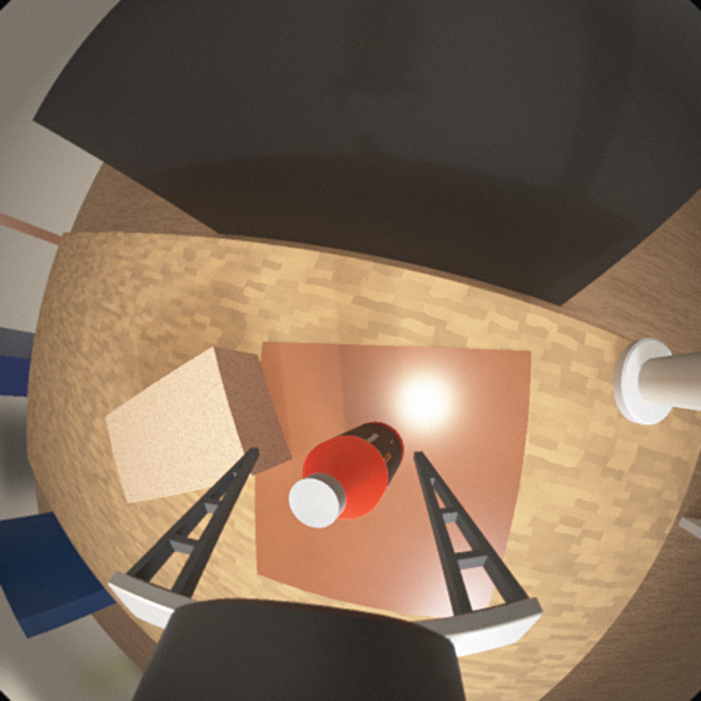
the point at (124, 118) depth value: 0.489 m
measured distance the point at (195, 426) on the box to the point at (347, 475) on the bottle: 0.185 m
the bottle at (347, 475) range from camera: 0.172 m
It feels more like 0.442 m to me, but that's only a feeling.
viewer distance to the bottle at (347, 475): 0.172 m
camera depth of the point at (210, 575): 0.347 m
